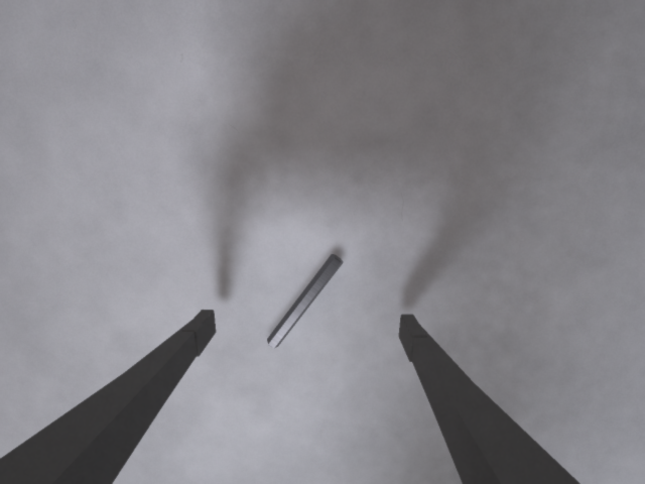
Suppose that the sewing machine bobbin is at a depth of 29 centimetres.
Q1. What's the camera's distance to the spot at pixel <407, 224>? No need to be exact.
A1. 15 centimetres

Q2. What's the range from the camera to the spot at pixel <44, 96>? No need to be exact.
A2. 14 centimetres

